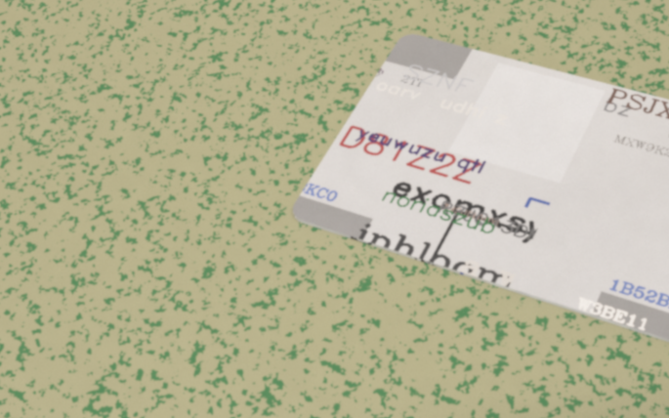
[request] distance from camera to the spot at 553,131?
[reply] 24.4 cm
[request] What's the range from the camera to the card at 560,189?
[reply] 23.5 cm
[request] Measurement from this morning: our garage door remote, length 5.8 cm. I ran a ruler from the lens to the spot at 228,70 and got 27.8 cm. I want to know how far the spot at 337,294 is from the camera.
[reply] 23.6 cm
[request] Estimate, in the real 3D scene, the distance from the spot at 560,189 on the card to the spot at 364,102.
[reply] 4.8 cm
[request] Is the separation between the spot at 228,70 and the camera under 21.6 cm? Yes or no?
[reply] no
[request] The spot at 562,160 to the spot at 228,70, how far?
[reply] 7.8 cm
